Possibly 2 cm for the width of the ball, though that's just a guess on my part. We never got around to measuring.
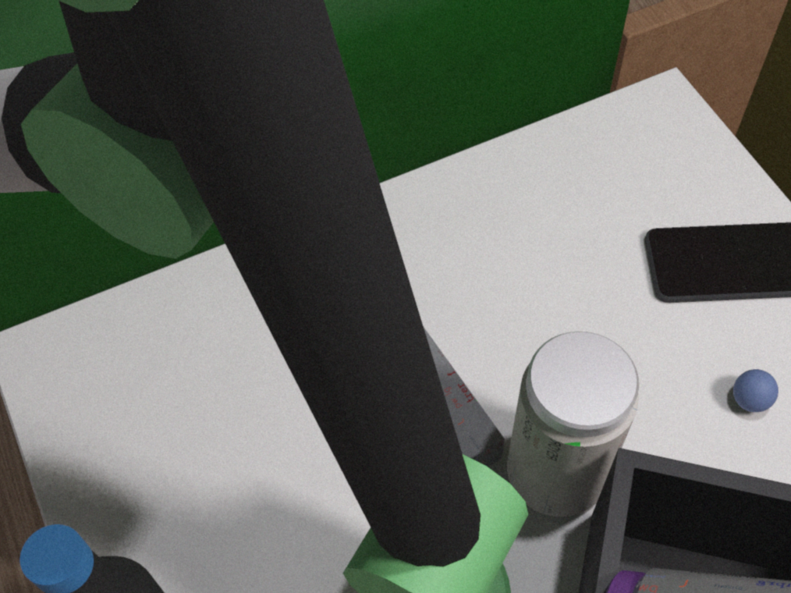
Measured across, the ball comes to 3 cm.
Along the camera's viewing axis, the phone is 84 cm out.
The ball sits 76 cm from the camera.
